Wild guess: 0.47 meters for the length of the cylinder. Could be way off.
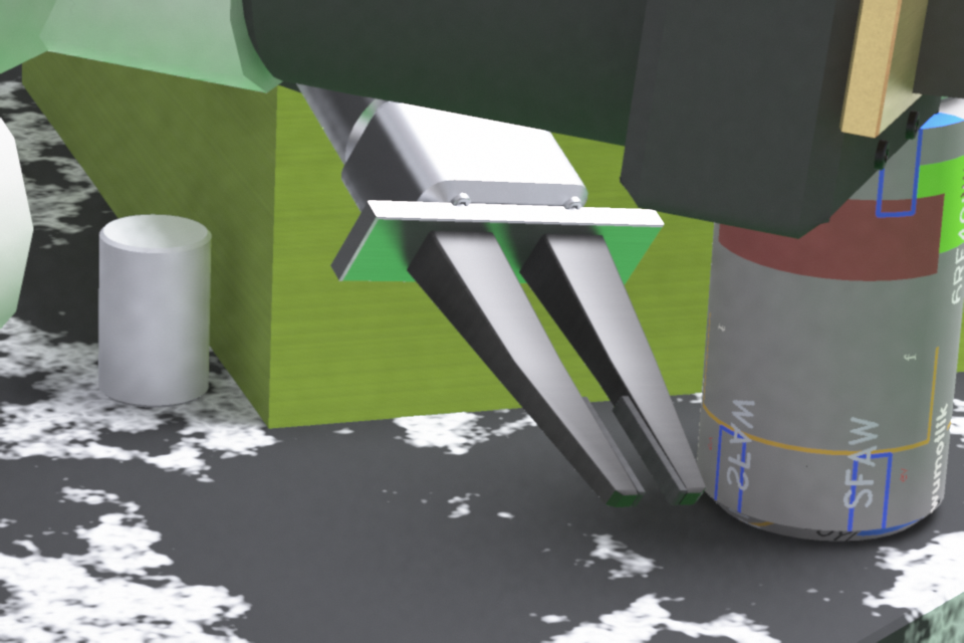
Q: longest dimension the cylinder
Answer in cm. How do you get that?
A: Depth ≈ 113.4 cm
Endpoints: (153, 407), (155, 215)
Apparent size = sqrt((155 - 153)^2 + (407 - 215)^2) = 192 px
Focal length ≈ 3450 px
Physical size = depth * apparent size / focal length = 113.4 * 192 / 3450 = 6.3 cm
